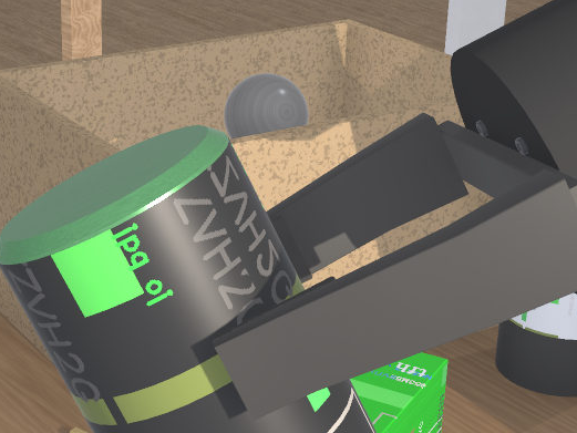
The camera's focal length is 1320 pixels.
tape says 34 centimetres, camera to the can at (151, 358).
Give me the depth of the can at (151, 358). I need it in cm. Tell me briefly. 34 centimetres, as you mentioned.
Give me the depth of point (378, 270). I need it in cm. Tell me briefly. 32.8 centimetres.
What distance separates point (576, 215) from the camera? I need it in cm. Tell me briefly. It's 32.5 centimetres away.
